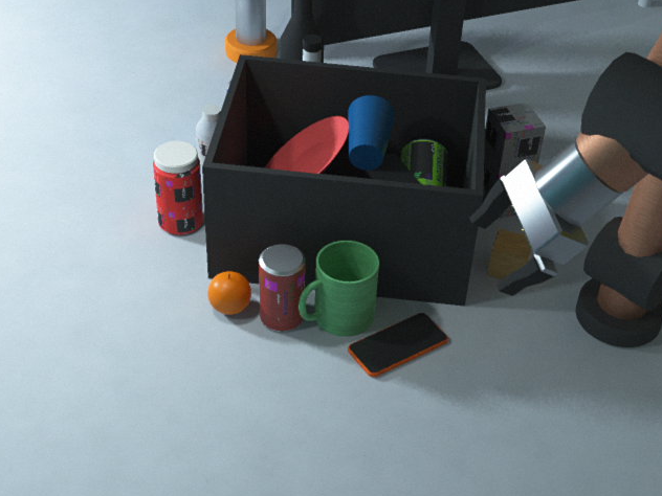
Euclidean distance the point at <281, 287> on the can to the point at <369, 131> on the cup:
28 centimeters
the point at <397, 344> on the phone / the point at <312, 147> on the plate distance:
37 centimeters
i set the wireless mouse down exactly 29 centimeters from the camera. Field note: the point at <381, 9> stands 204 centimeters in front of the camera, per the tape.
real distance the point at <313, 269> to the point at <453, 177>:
36 centimeters
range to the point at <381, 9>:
204 centimeters
